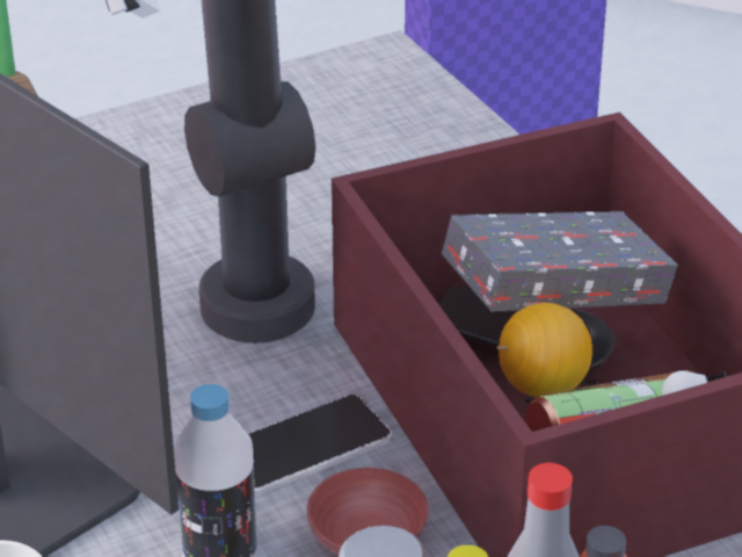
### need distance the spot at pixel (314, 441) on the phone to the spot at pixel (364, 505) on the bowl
0.09 m.

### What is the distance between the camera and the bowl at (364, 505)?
1.61 m.

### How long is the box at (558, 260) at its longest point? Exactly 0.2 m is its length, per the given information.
0.2 m.

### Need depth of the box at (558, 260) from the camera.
1.65 m.

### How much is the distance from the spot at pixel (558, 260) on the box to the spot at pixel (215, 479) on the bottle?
0.37 m.

